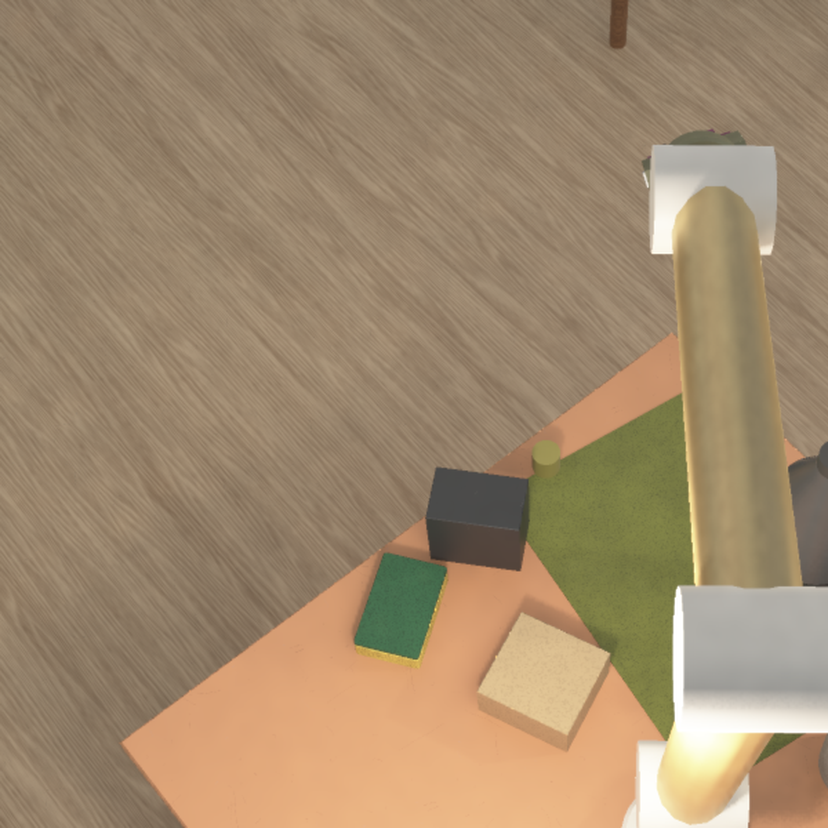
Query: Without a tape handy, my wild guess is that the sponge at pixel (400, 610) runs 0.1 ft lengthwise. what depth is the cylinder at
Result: The camera is 5.8 ft from the cylinder.
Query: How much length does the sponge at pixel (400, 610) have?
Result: About 0.3 ft, I think.
